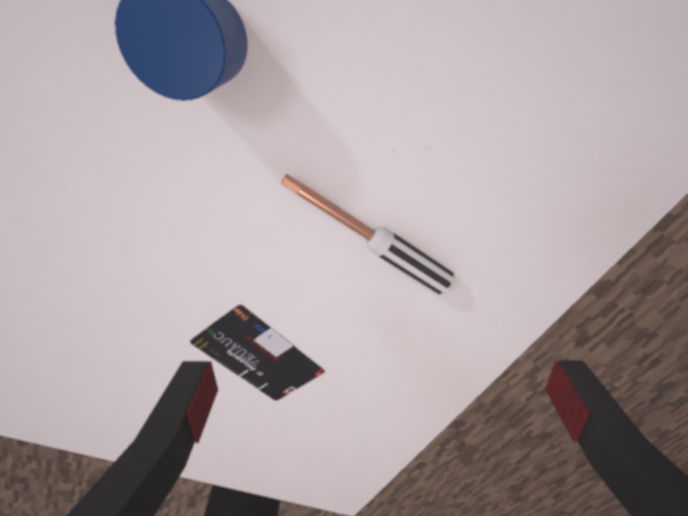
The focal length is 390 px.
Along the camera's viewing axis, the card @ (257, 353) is 11.1 in out.
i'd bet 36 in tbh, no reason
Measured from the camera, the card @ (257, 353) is 11.1 in away.
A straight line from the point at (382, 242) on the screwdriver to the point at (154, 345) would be 7.2 in long.
